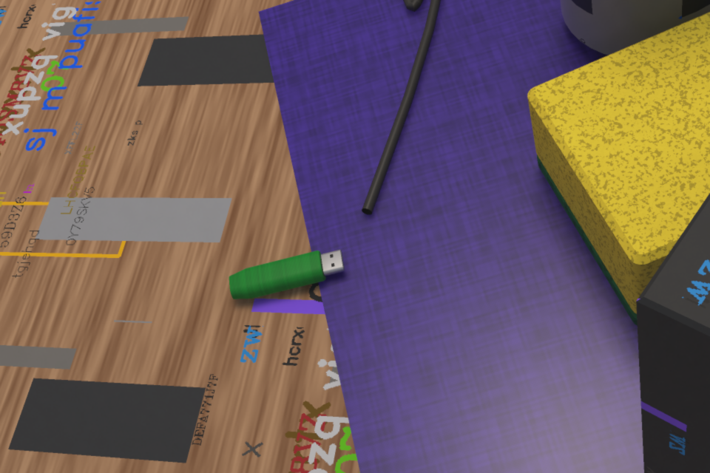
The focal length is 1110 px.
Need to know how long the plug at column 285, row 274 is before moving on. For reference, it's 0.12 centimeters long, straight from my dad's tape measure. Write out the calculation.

0.12 centimeters can't be right, so I'll go by the picture.
Distance ~ 36.3 cm
Opposite edges: (230, 288), (343, 260)
Size in pixels = sqrt((343 - 230)**2 + (288 - 260)**2) = 116 px
True size = distance * size in pixels / focal length = 36.3 * 116 / 1110 = 3.8 cm
